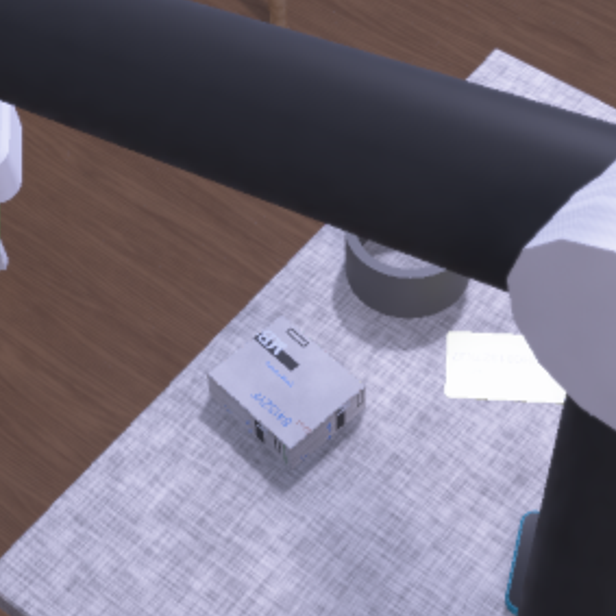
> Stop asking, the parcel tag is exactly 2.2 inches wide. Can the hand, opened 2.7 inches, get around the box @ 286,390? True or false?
false
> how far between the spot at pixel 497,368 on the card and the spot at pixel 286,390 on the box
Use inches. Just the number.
5.9
